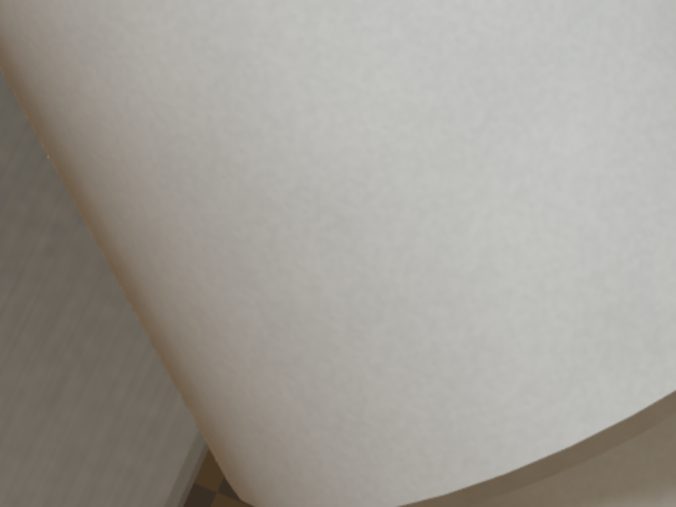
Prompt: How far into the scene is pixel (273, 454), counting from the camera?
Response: 360 mm

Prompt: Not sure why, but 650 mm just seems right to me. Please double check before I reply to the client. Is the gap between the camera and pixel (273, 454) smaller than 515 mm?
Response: Yes

